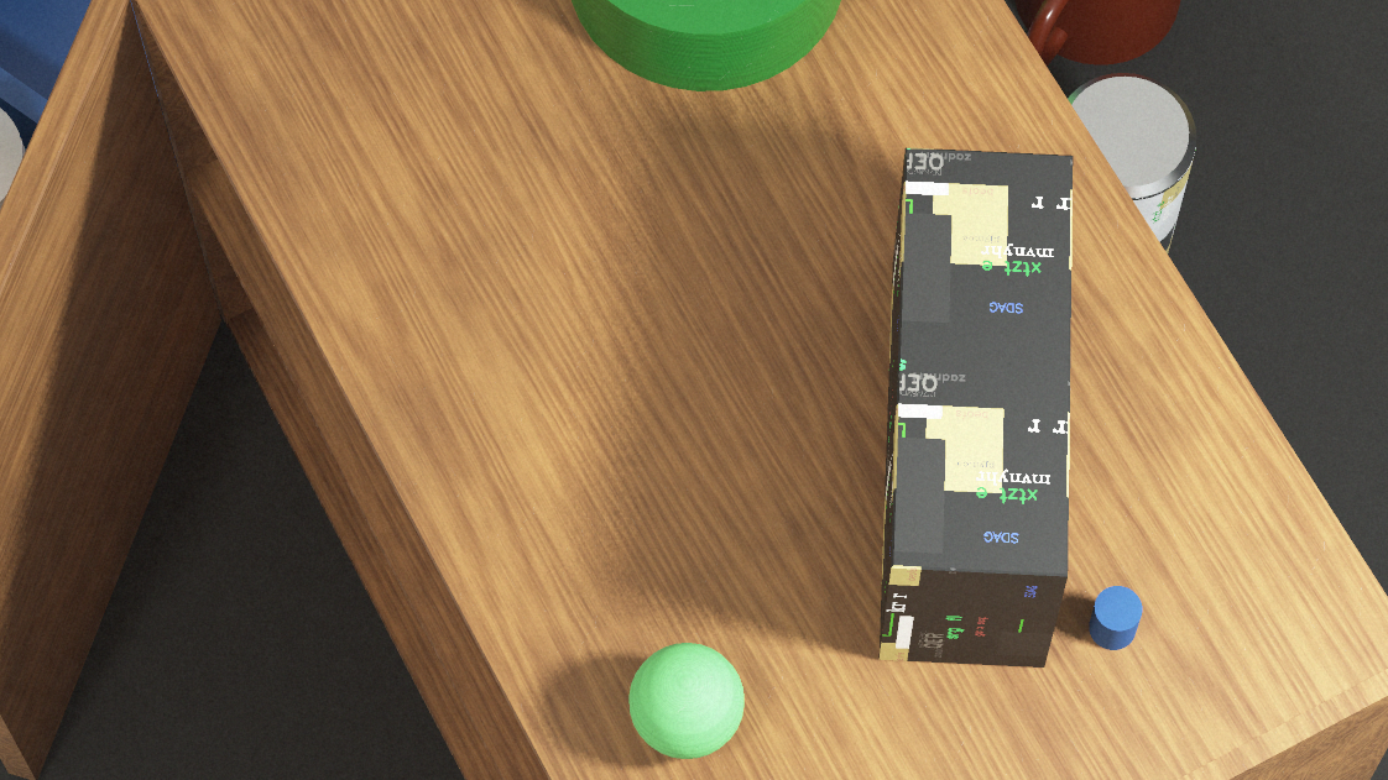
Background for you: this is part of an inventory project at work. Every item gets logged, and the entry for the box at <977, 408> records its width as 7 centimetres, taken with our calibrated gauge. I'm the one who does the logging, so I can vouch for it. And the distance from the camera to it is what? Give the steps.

Actual size ≈ 7.0 cm, as given
Edge pixels: (889, 404), (1069, 410)
Size in the image = √((1069 - 889)² + (410 - 404)²) = 180 px
Focal length ≈ 3700 px
Depth = focal length · actual size / size in the image = 3700 · 7.0 / 180 = 143.9 cm
